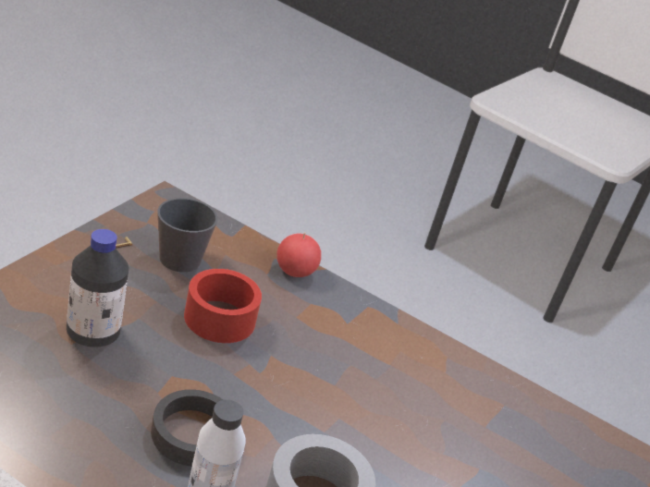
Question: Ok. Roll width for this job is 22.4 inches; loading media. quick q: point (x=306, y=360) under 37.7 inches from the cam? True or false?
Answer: false

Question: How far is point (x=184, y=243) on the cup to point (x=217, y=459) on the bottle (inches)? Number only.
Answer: 16.2

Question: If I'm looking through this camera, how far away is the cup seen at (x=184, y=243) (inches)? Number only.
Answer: 51.4

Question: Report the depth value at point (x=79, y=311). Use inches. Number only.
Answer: 45.4

